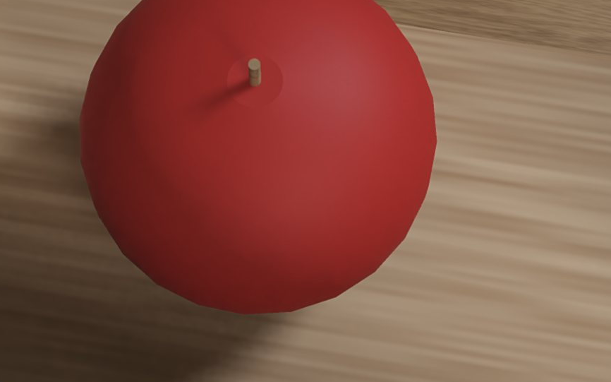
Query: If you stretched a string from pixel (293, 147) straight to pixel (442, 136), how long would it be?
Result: I get 8.9 cm.
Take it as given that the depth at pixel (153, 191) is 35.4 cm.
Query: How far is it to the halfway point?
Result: It works out to 17.7 cm.
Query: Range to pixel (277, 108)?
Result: The depth is 34.8 cm.
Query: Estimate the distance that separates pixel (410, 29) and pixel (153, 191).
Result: I get 11.2 cm.
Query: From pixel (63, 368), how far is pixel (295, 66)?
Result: It comes to 11 cm.
